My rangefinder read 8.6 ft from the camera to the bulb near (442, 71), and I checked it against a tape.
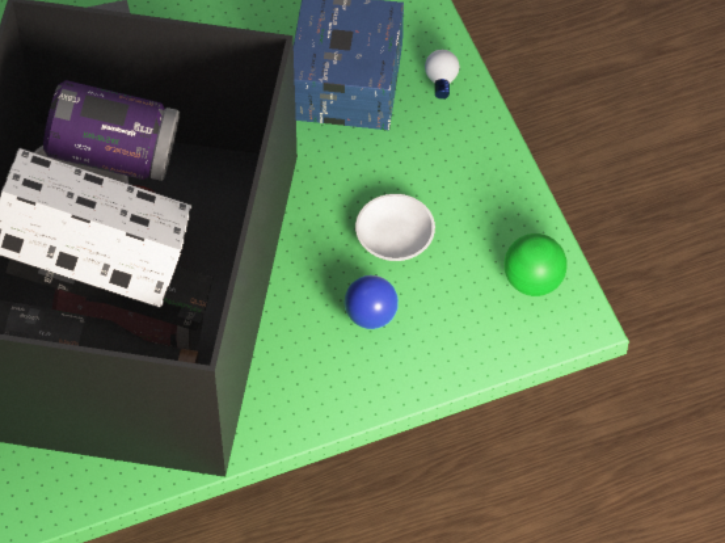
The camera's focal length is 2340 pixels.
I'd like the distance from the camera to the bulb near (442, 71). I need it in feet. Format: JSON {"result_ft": 8.6}
